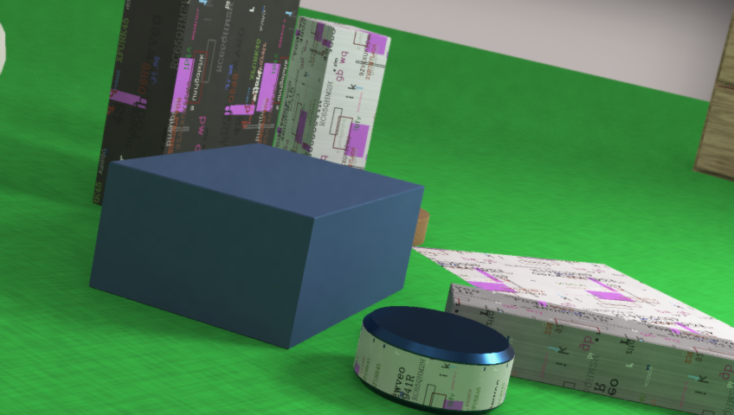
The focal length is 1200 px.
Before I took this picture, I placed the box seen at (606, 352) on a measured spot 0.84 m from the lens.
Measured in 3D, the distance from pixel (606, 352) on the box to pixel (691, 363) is 0.06 m.
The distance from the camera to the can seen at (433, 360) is 0.729 m.
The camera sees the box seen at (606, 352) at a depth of 0.84 m.
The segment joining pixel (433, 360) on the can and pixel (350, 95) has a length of 0.612 m.
